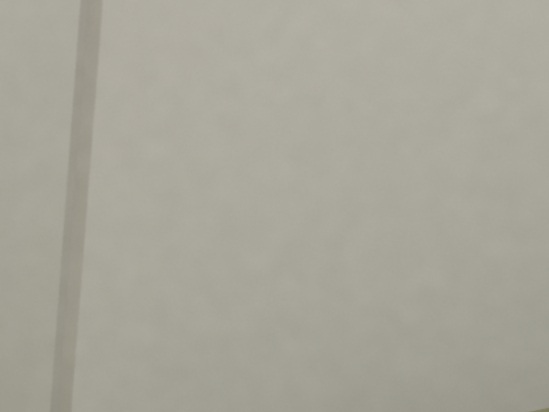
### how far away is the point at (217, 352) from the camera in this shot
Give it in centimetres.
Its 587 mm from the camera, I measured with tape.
58.7

